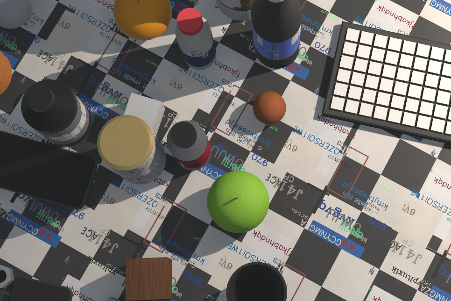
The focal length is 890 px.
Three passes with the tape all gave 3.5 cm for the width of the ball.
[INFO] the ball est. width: 3.5 cm
